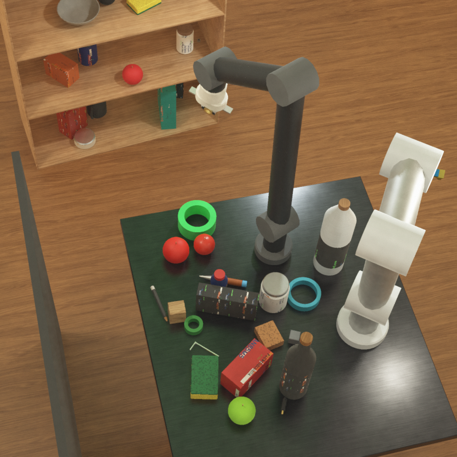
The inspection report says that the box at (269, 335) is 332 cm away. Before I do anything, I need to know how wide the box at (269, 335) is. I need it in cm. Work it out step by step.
Depth ≈ 332.0 cm (as stated)
Endpoints: (259, 340), (278, 331)
Apparent span = √((278 - 259)² + (340 - 331)²) = 21 px
Focal length ≈ 940 px
Actual span = depth × apparent span / focal length = 332.0 × 21 / 940 = 7.4 cm
